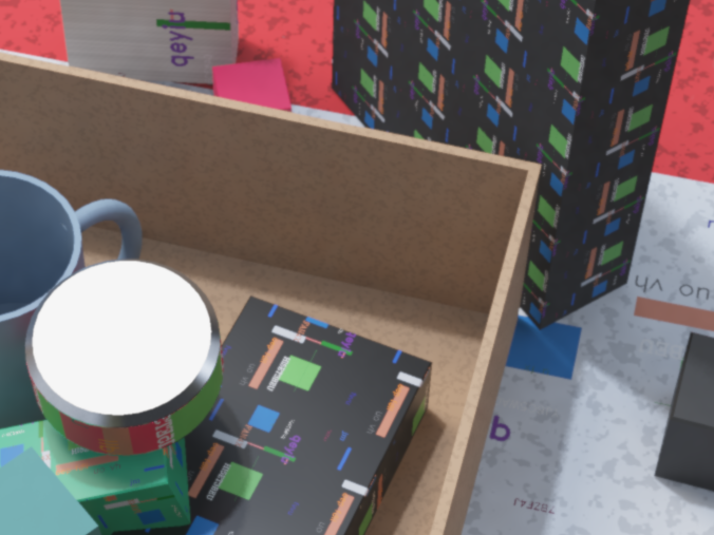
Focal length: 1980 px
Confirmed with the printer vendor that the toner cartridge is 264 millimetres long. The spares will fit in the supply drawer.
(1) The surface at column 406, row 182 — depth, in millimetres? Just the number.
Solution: 947
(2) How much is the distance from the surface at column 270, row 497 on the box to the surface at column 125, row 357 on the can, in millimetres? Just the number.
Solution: 100
